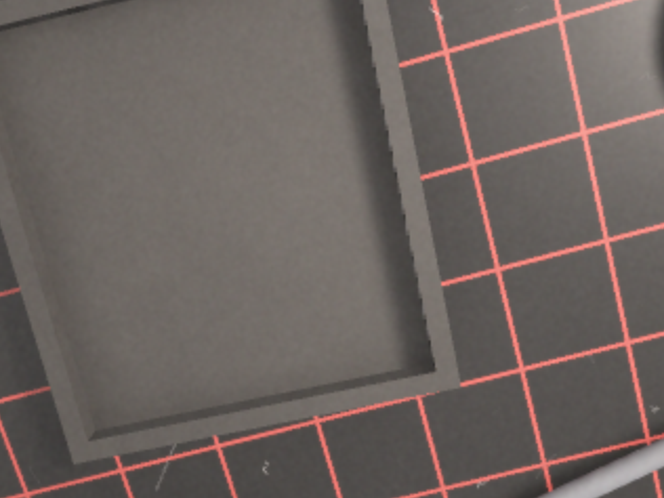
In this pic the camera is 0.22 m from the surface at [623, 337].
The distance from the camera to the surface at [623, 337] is 0.22 m.
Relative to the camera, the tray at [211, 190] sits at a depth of 0.21 m.
